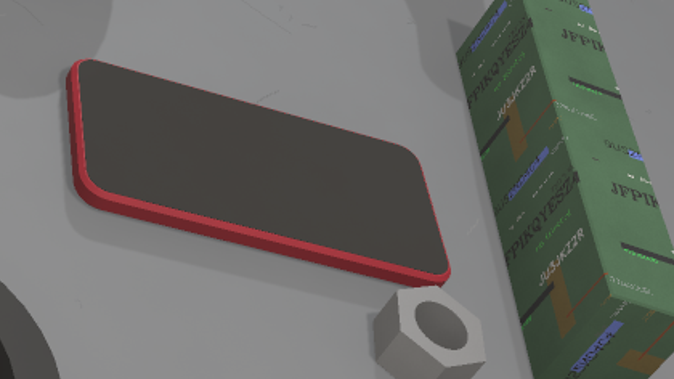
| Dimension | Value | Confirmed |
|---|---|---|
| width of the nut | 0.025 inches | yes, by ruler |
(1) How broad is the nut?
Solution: 0.025 inches can't be right. It looks like about 1.4 inches.
